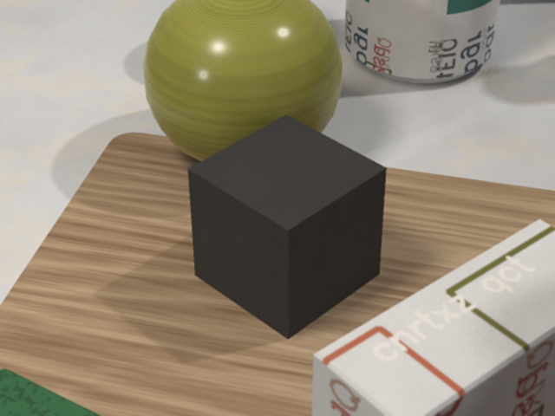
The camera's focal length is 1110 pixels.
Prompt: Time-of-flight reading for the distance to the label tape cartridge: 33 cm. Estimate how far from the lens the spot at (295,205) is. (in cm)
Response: 35.1 cm.

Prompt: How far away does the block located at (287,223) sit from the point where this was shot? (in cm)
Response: 34.4 cm.

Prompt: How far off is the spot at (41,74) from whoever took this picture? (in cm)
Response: 51 cm.

